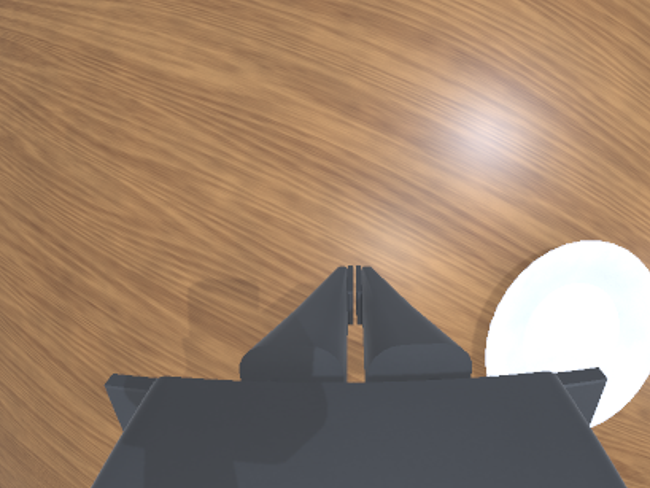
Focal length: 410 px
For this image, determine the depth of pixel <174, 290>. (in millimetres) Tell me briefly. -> The distance from the camera to pixel <174, 290> is 309 mm.
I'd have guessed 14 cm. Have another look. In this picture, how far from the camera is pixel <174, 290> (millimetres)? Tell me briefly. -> Pixel <174, 290> sits 309 mm from the camera.
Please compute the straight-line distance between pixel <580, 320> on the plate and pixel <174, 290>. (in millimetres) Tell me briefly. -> Pixel <580, 320> on the plate and pixel <174, 290> are 313 mm apart.
